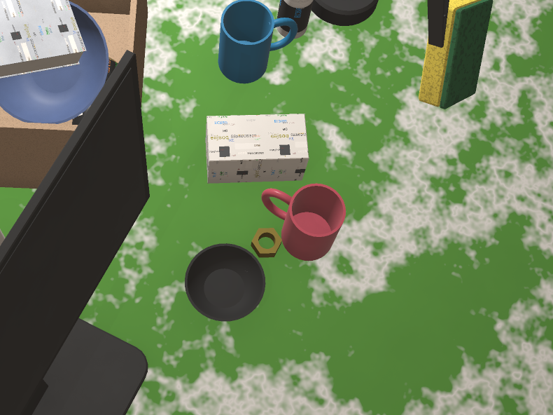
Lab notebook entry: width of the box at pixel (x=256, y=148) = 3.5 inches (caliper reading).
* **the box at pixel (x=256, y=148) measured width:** 3.5 inches
